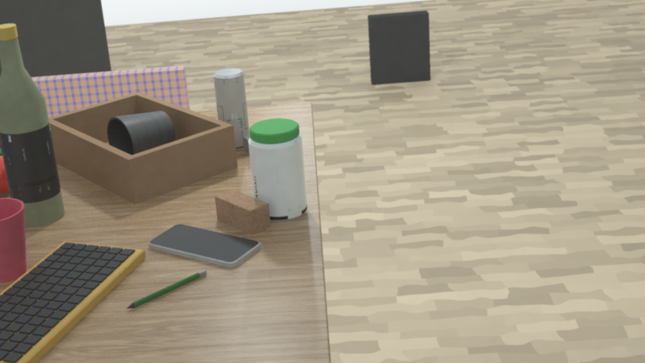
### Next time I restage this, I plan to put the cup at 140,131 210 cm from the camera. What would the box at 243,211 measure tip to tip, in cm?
9

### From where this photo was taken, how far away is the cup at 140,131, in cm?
162.8

